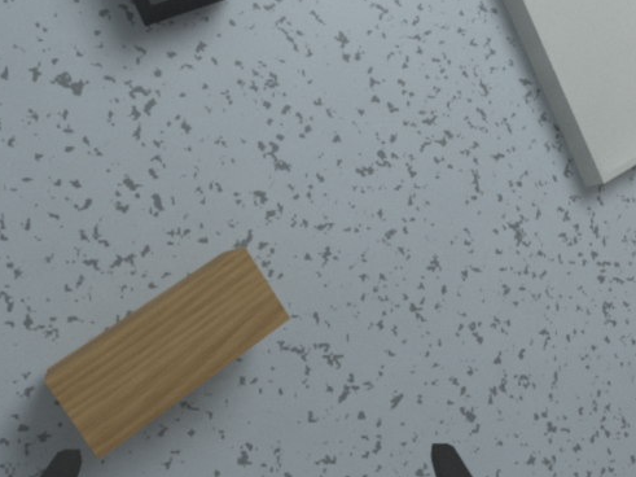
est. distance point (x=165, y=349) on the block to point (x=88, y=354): 2.6 centimeters
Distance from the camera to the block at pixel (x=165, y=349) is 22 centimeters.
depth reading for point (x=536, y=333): 32.3 centimeters
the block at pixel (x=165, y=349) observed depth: 22 centimeters
